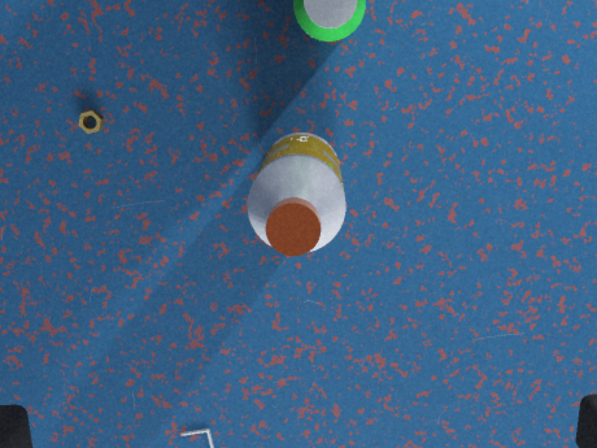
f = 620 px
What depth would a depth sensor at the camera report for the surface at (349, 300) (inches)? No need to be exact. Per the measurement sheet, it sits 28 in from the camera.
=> 28
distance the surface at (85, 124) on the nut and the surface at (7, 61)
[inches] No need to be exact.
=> 4
